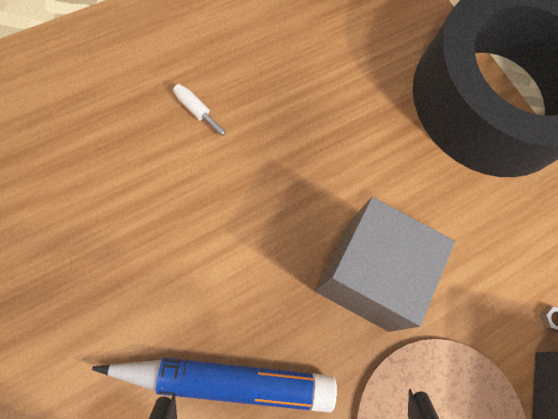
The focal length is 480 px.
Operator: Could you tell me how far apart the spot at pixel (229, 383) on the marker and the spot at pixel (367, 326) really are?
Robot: 85 millimetres.
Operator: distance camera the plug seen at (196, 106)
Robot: 294 millimetres.
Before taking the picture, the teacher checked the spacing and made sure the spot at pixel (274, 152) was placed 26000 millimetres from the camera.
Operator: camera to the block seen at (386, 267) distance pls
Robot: 236 millimetres.
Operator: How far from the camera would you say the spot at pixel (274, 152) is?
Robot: About 301 millimetres, going by the photo. Is 26000 millimetres a typo?
